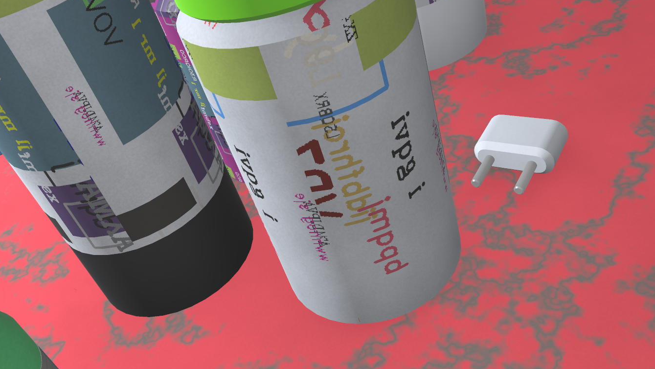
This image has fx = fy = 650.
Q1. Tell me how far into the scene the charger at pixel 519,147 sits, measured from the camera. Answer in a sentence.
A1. The charger at pixel 519,147 sits 0.285 meters from the camera.

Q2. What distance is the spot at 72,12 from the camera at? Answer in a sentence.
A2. The camera is separated from the spot at 72,12 by 0.206 meters.

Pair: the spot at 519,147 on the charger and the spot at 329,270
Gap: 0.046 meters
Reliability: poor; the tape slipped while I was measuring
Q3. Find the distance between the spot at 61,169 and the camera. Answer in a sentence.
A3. The z-distance from the camera to the spot at 61,169 is 0.233 meters.

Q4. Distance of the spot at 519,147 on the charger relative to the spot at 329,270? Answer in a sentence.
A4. Measured in 3D, the distance from the spot at 519,147 on the charger to the spot at 329,270 is 0.111 meters.

